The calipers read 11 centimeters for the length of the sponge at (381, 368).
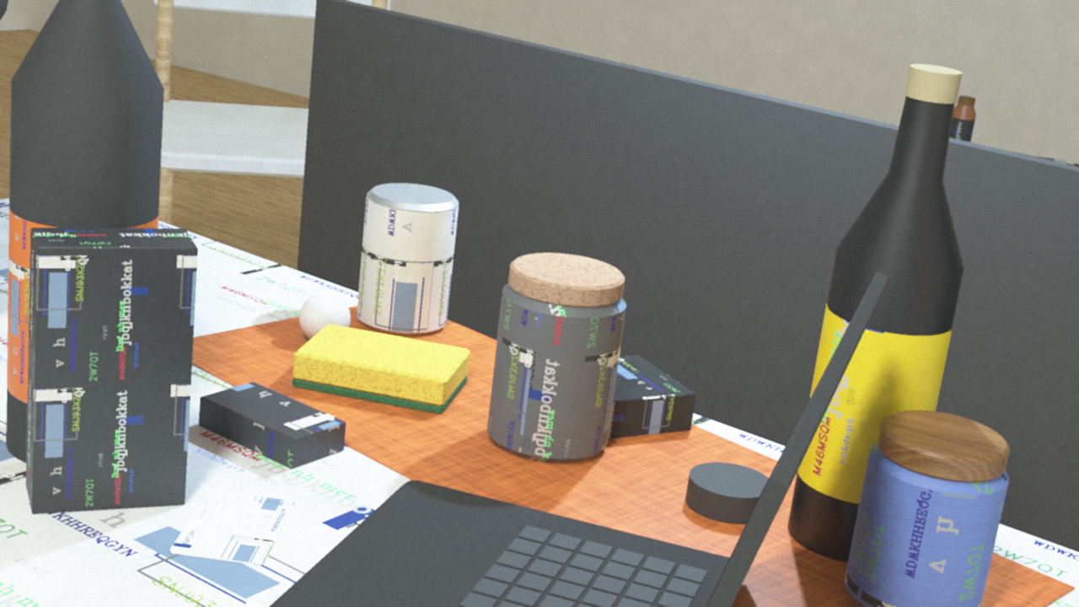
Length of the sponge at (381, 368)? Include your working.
Physical size ~ 11.0 cm, as given
So the length is 11.0 cm.
